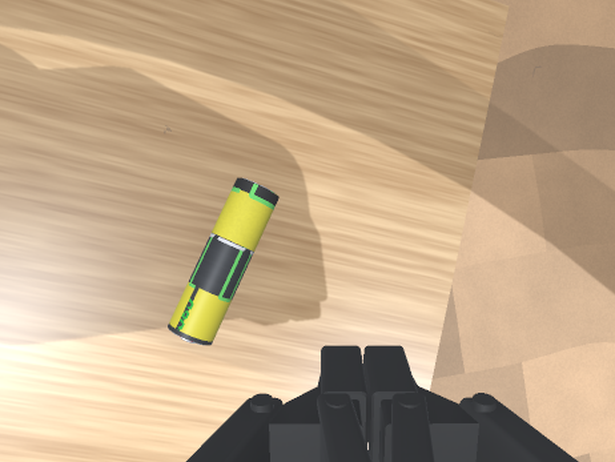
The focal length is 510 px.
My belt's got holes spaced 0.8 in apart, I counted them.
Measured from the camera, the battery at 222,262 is 5.9 in away.
